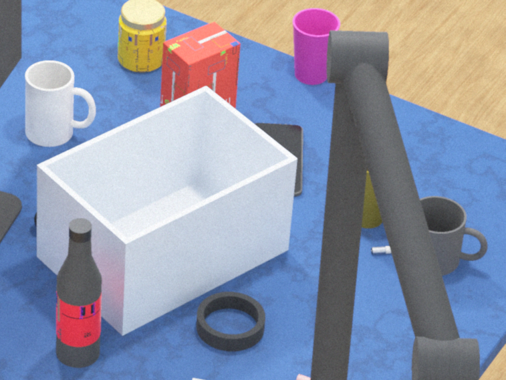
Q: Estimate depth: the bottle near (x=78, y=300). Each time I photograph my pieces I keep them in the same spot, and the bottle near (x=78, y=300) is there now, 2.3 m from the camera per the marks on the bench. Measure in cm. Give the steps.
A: Distance ≈ 230.0 cm (from the question)
So the depth is 230.0 cm.
